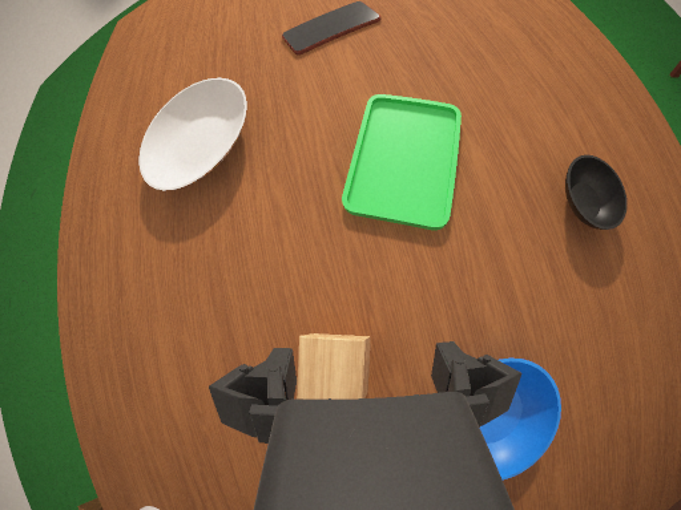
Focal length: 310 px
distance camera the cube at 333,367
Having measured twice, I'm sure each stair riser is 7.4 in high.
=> About 9 in.
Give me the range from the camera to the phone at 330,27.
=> About 15 in.
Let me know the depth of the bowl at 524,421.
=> About 9 in.
